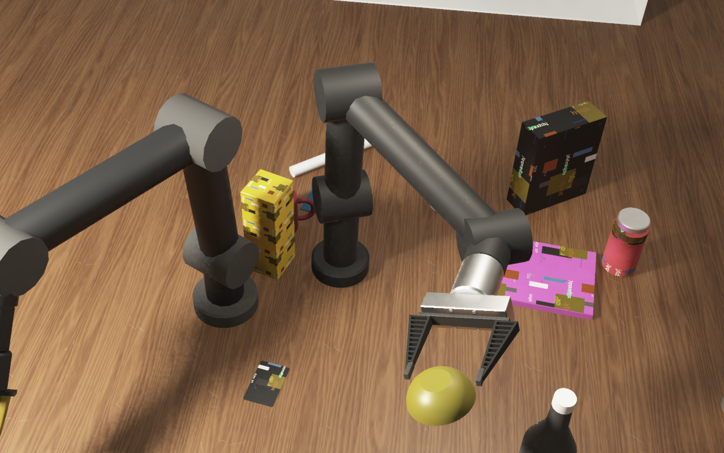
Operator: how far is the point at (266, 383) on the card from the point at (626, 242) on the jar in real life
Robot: Straight line: 72 cm.
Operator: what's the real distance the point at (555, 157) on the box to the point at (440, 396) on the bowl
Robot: About 80.4 cm, straight-line.
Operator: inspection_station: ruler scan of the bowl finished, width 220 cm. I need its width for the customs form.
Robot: I think there's been a mix-up: it looks like 8.8 cm, not 220 cm.
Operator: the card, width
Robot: I'd estimate 5.3 cm.
